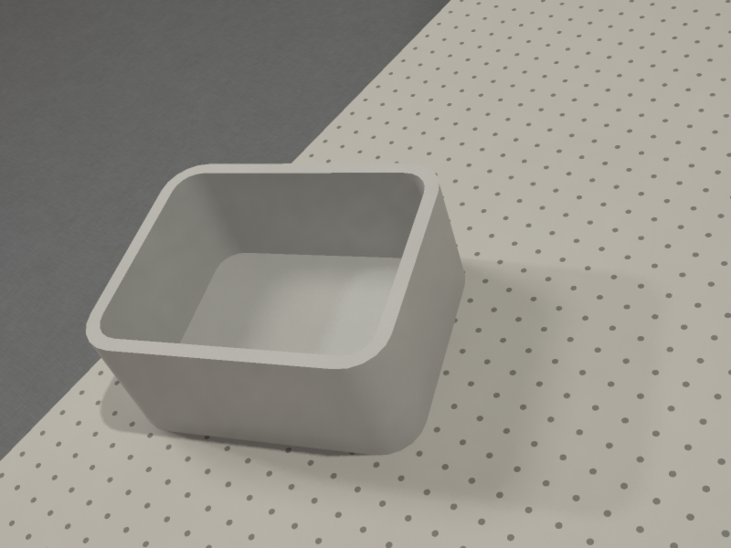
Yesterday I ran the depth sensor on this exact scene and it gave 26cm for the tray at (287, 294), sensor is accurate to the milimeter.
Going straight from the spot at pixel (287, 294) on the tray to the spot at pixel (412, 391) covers 6cm.
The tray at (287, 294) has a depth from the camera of 26cm.
